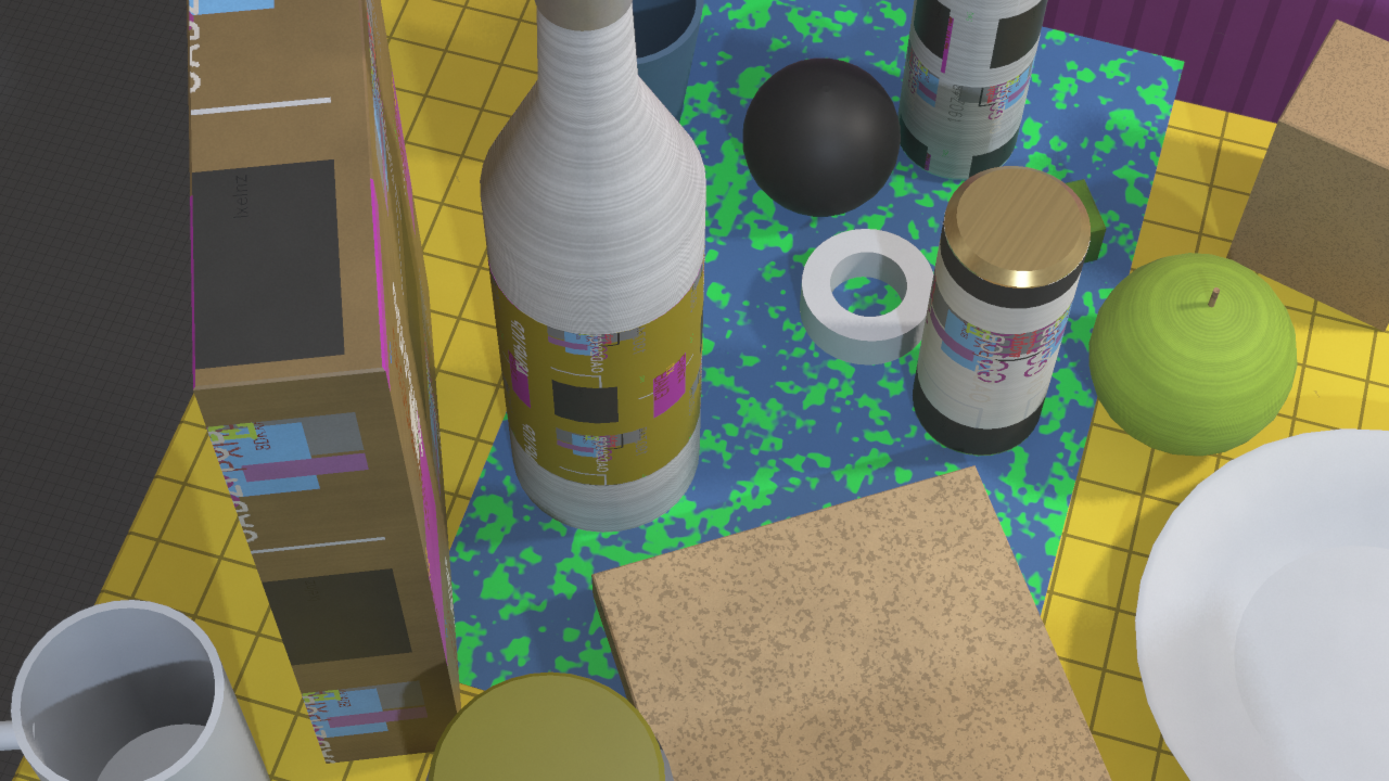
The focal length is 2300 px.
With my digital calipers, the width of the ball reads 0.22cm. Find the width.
It looks closer to 6.5cm, so I'd double-check that 0.22cm.

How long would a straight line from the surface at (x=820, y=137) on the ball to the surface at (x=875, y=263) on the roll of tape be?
I get 6.2cm.

